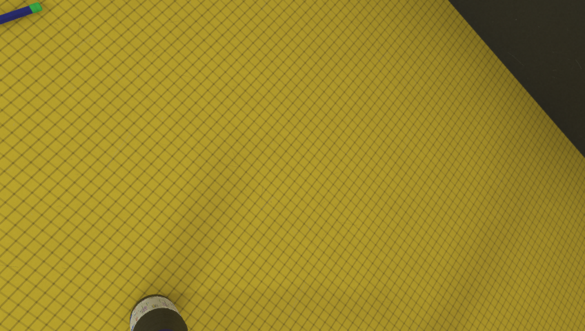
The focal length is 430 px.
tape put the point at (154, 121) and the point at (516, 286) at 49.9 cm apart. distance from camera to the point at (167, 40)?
The camera is 43.3 cm from the point at (167, 40).
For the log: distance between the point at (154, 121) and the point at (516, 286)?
Straight line: 49.9 cm.
